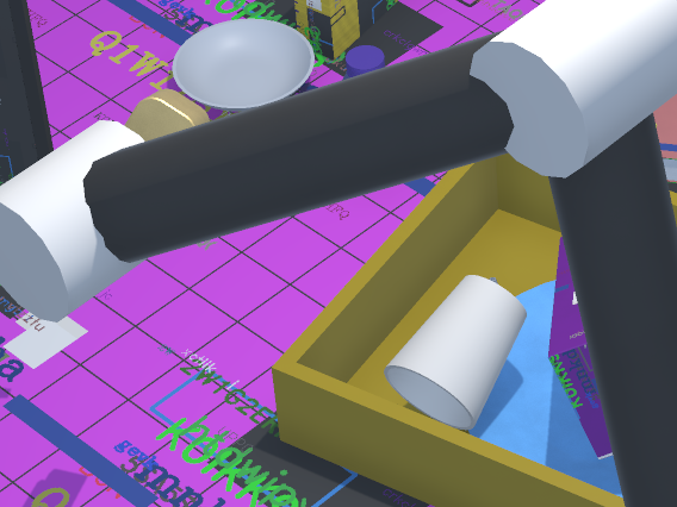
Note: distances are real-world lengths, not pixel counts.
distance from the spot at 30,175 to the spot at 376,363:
0.54 meters.
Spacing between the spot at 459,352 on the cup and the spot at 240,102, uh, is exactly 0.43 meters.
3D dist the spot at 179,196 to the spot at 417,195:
0.68 meters.
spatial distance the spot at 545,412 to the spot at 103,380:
0.33 meters.
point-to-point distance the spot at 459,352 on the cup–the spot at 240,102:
0.43 meters.
